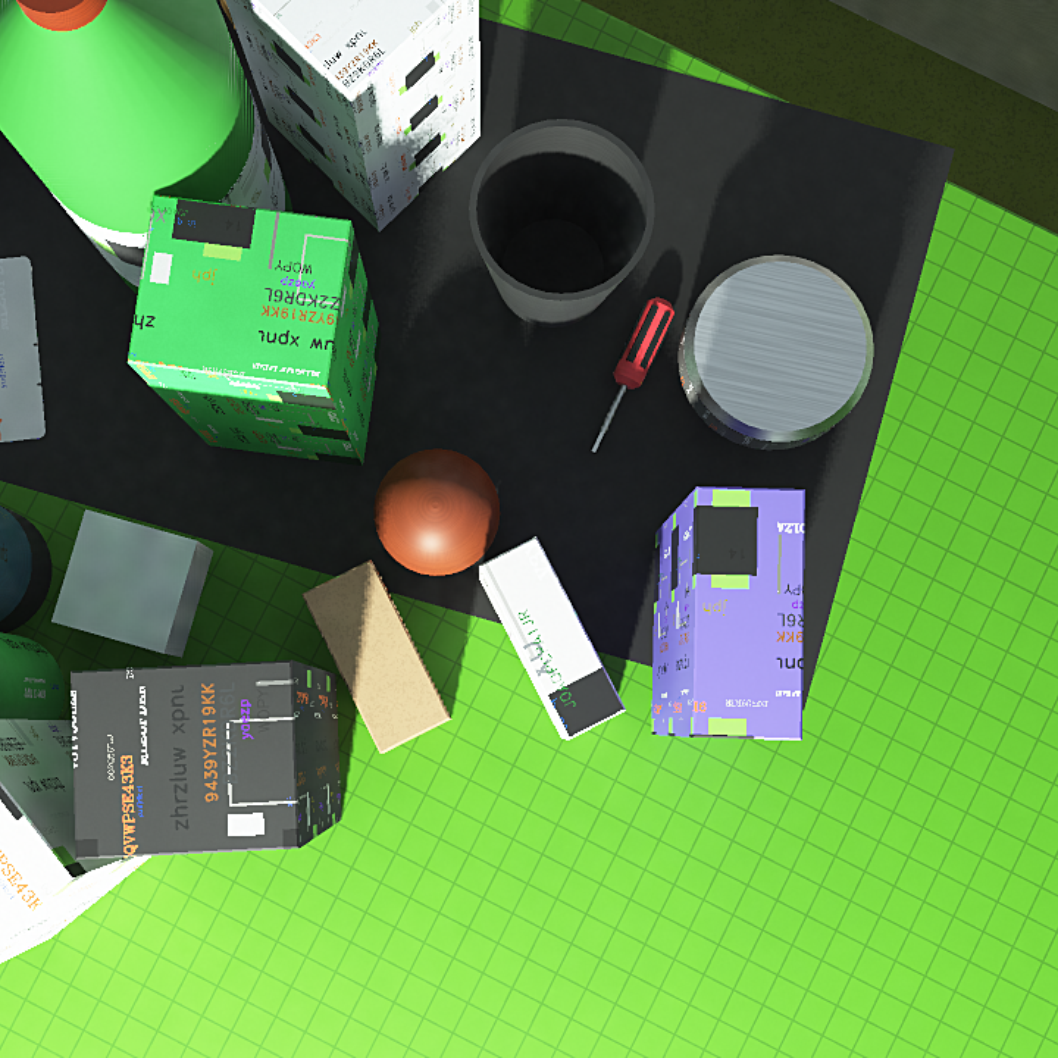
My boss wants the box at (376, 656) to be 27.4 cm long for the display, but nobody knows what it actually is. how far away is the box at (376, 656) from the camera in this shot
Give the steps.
Real size ≈ 7.6 cm
Opposite edges: (337, 578), (415, 734)
Size in the image = √((415 − 337)² + (734 − 578)²) = 174 px
Focal length ≈ 1930 px
Distance from the camera = focal length × real size / size in the image = 1930 × 7.6 / 174 = 84.3 cm
